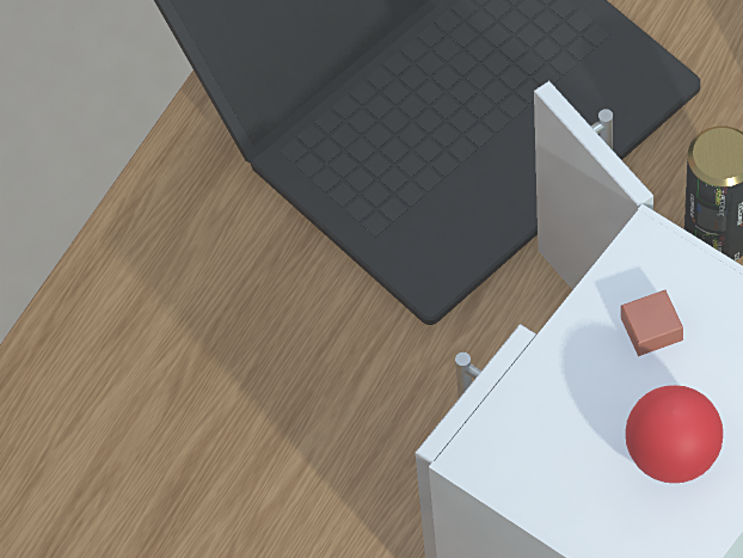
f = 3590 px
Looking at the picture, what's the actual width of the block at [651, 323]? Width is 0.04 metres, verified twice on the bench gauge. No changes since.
0.04 metres
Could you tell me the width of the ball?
approx. 0.07 metres
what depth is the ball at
approx. 2.61 metres
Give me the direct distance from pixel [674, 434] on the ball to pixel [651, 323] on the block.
approx. 0.12 metres
